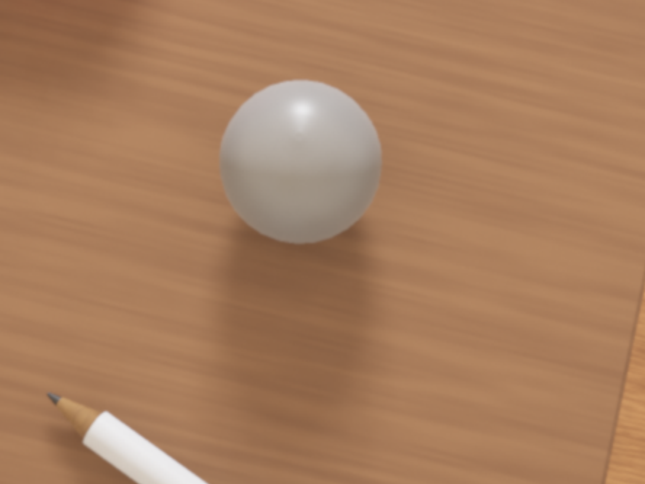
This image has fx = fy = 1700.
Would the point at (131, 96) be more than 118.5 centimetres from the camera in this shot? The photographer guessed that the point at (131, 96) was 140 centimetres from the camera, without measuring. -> No
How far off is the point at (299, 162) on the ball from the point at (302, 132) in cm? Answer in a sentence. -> In the real scene, the point at (299, 162) on the ball and the point at (302, 132) are separated by 1.2 centimetres, point to point.
